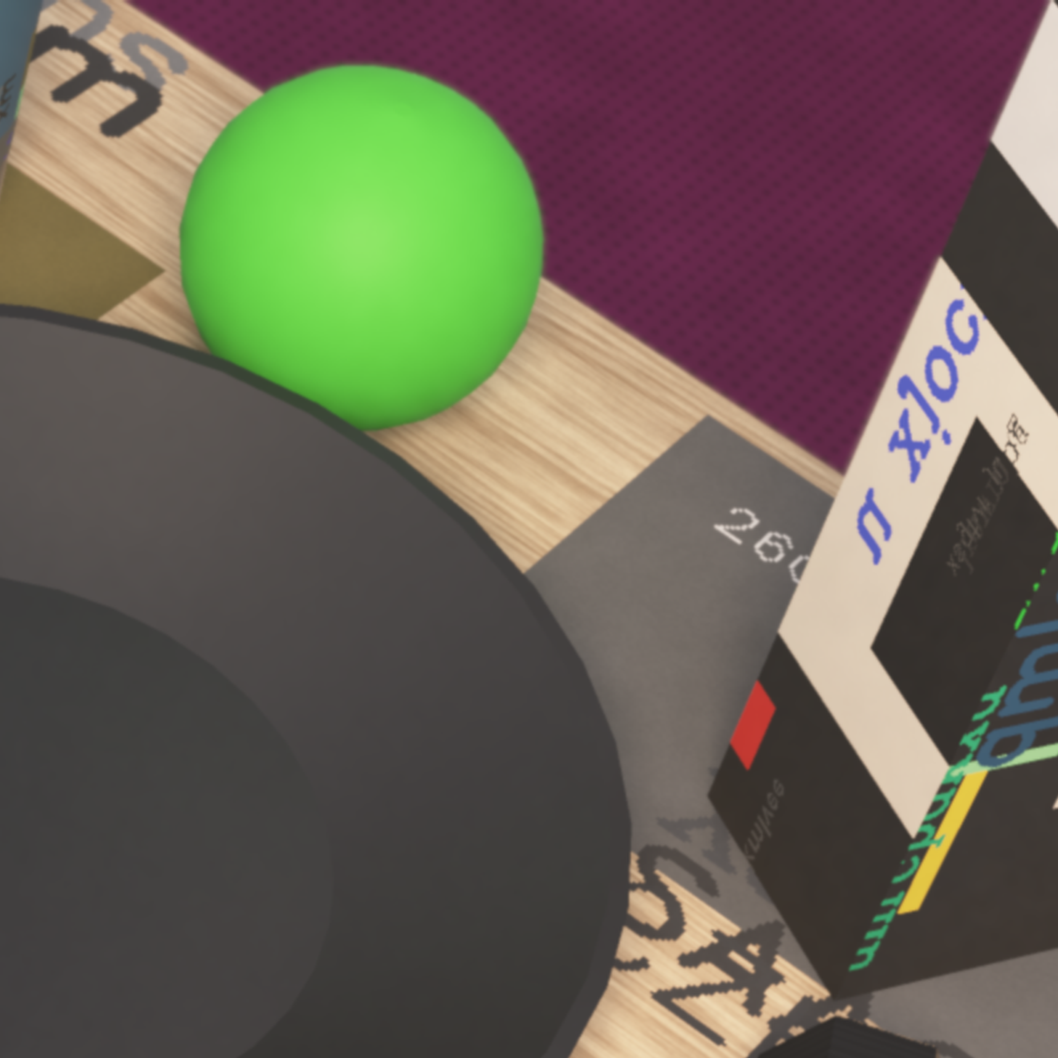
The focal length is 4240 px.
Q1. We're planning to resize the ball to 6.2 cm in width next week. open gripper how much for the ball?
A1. I'd say 5.5 cm.

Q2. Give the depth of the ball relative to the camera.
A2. Roughly 63.3 cm from the viewpoint.

